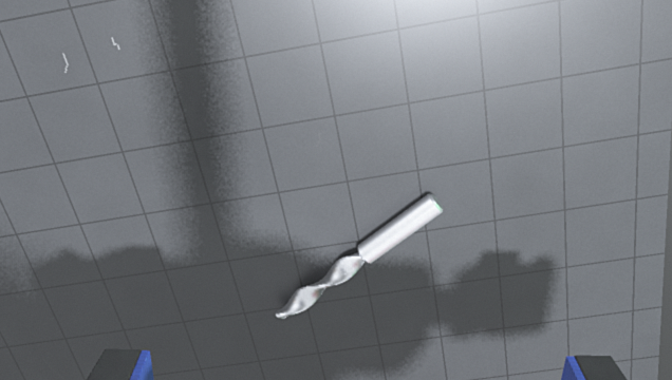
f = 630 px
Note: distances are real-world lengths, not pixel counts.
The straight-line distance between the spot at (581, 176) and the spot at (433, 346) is 8.5 centimetres.
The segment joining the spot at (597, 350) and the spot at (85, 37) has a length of 21.4 centimetres.
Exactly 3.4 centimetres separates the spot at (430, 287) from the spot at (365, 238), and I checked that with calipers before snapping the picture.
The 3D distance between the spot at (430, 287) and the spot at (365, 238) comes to 3.4 centimetres.
